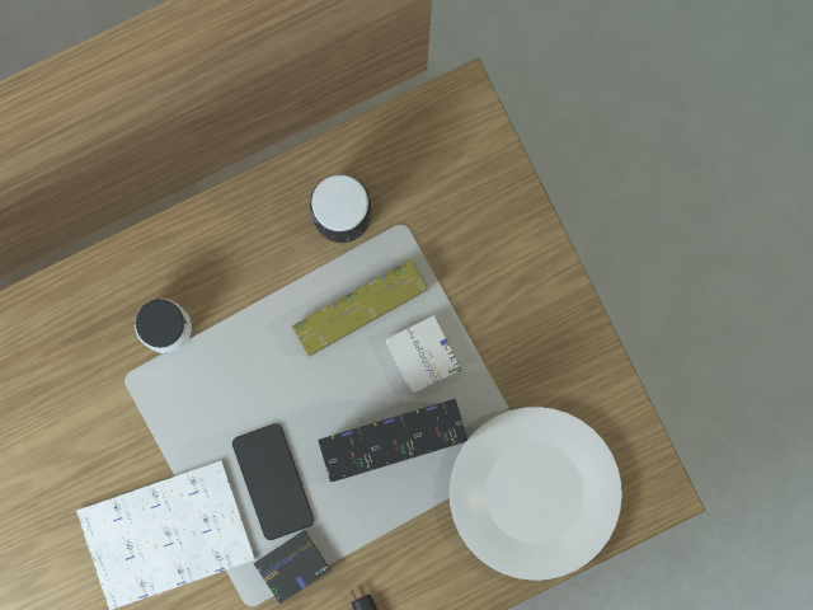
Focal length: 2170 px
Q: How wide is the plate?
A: 0.24 meters.
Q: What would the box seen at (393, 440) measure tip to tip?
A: 0.2 meters.
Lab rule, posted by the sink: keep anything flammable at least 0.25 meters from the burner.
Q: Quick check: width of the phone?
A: 0.08 meters.
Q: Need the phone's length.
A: 0.16 meters.
